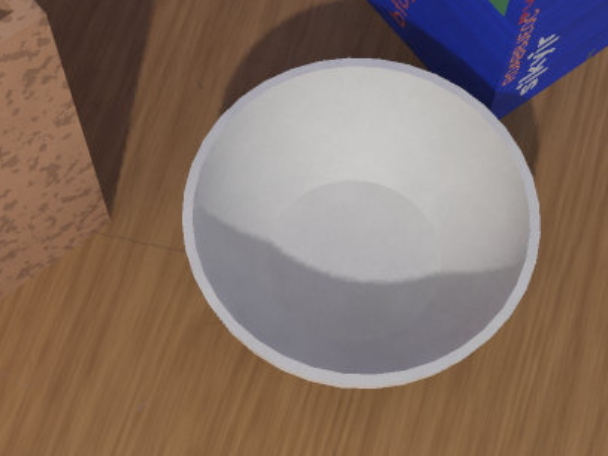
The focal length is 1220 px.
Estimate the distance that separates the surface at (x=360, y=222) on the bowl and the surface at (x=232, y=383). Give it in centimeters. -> 6.7 centimeters
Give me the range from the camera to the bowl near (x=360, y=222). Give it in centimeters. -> 39.6 centimeters
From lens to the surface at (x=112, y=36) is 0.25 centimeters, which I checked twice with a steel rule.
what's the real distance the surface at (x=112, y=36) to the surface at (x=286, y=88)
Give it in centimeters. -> 8.2 centimeters
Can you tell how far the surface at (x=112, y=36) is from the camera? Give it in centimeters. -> Roughly 42.7 centimeters. The 0.25 centimeters figure must have the wrong number or unit.
